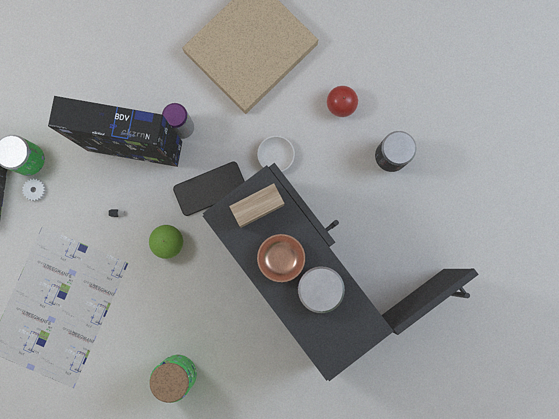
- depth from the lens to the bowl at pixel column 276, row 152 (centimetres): 165
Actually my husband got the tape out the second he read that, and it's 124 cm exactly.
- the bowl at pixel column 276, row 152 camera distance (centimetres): 124
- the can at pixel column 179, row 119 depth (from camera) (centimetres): 114
